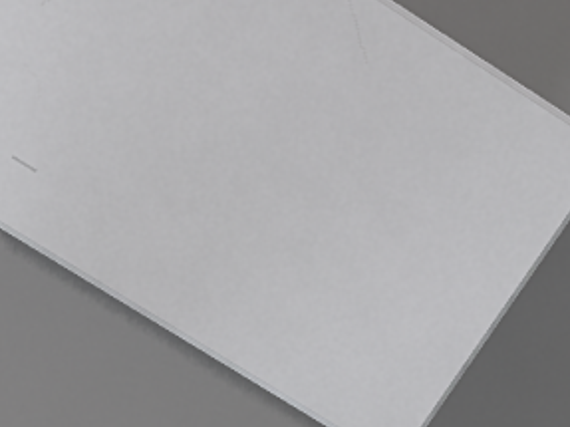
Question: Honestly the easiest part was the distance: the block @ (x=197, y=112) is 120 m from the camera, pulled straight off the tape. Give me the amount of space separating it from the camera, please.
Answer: It looks closer to 121 mm, so I'd double-check that 120 m.

